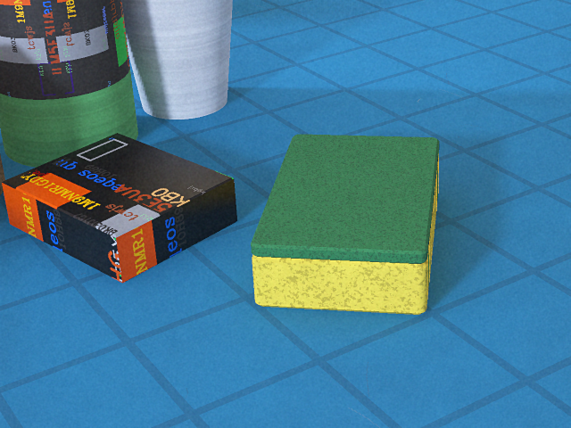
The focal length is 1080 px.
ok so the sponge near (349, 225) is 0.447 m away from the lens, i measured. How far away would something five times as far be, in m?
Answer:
2.235m
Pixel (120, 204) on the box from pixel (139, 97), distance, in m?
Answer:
~0.192m
